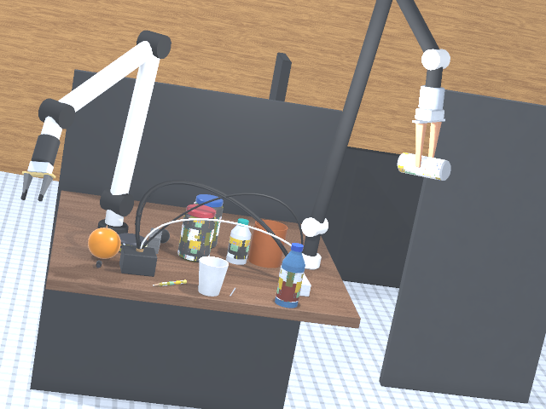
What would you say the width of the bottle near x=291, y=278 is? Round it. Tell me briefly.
The width across the bottle near x=291, y=278 works out to 5 centimetres.

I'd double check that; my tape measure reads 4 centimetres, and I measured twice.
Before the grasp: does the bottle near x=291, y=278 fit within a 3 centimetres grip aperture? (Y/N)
N.

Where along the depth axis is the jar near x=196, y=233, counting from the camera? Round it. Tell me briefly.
The z-distance from the camera to the jar near x=196, y=233 is 251 centimetres.

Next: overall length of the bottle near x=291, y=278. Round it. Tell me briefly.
The overall length of the bottle near x=291, y=278 works out to 12 centimetres.

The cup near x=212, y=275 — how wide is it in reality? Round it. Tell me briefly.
The width of the cup near x=212, y=275 is 5 centimetres.

